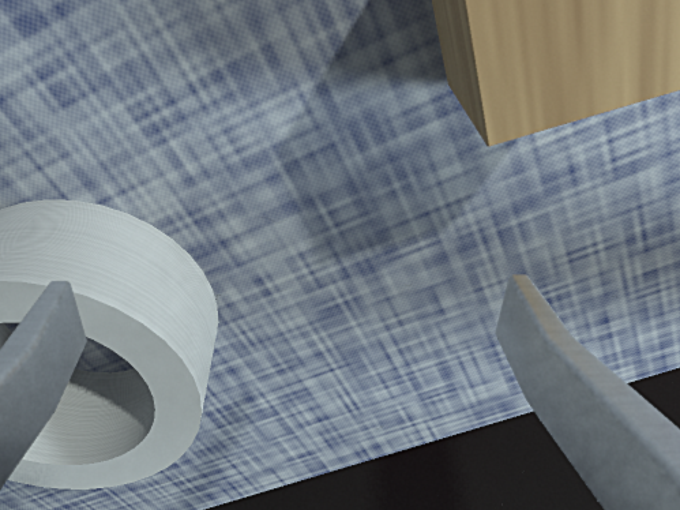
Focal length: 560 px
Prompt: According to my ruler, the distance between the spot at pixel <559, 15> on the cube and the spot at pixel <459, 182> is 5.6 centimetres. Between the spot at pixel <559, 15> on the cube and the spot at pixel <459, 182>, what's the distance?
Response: 5.6 centimetres

